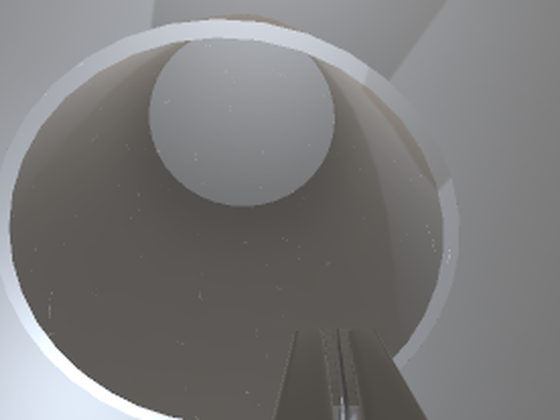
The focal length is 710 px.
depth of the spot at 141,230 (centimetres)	19
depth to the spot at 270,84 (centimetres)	21
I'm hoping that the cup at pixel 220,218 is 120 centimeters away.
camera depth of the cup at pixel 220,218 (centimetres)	22
